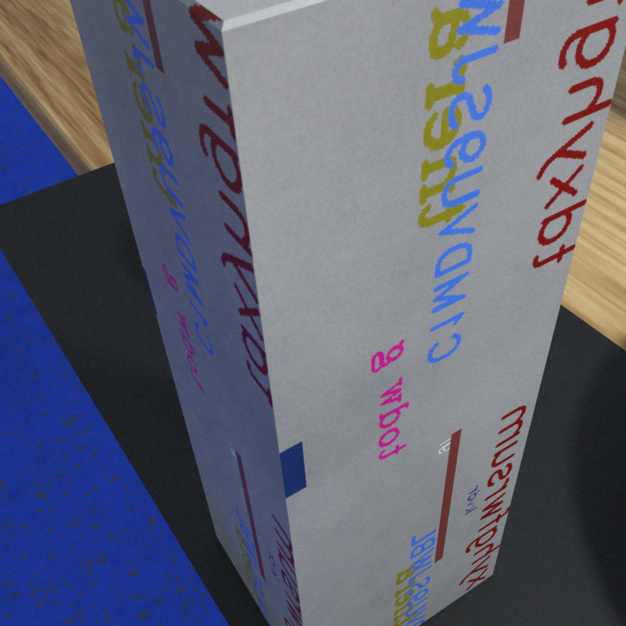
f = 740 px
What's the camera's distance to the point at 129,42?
Approximately 11.7 cm

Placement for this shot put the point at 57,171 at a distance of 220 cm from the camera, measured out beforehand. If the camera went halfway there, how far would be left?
110 cm

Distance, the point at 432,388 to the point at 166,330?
Approximately 7.3 cm

